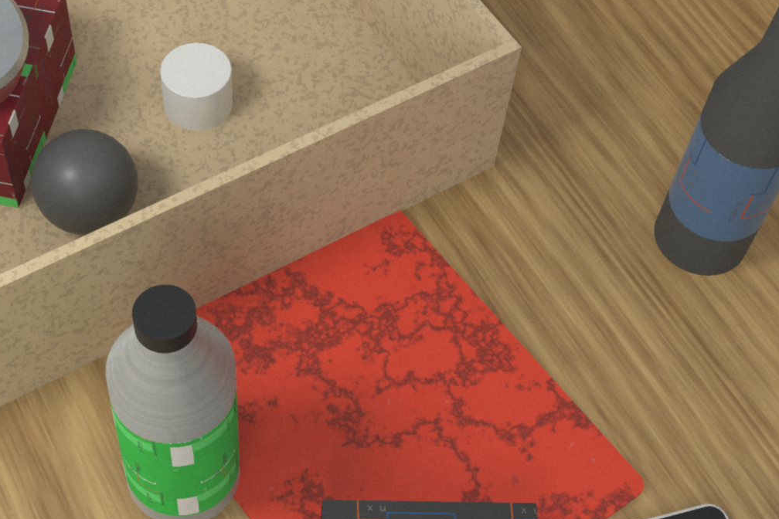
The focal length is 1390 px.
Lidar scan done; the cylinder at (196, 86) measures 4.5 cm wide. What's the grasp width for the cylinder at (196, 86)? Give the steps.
Real size = 4.5 cm (given)
There's nothing to calculate: the width is 4.5 cm.
